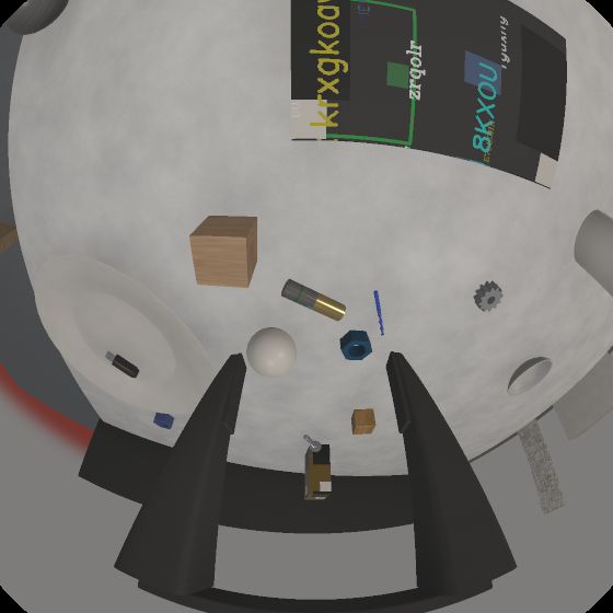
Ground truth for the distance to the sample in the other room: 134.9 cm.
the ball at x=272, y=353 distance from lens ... 19.4 cm.
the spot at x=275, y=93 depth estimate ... 11.2 cm.
